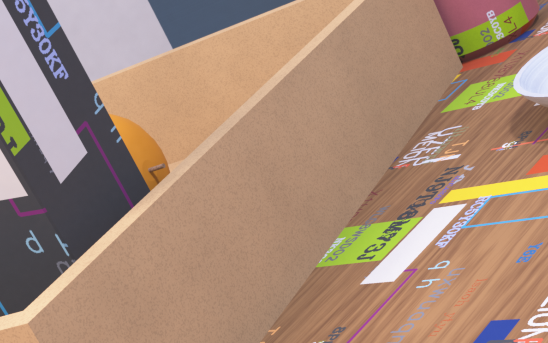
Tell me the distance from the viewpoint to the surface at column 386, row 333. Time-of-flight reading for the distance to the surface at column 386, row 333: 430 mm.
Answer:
430 mm.
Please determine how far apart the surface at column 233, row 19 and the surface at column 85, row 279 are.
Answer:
3599 mm.
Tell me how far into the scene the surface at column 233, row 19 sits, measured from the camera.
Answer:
3960 mm.
